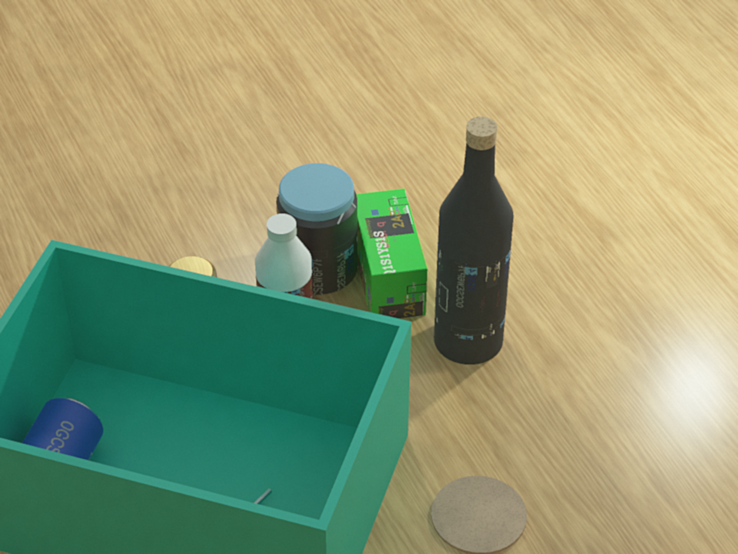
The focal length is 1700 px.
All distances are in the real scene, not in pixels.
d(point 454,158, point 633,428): 0.5 m.
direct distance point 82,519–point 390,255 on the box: 0.5 m.
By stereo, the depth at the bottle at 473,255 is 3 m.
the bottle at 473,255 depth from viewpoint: 3 m.
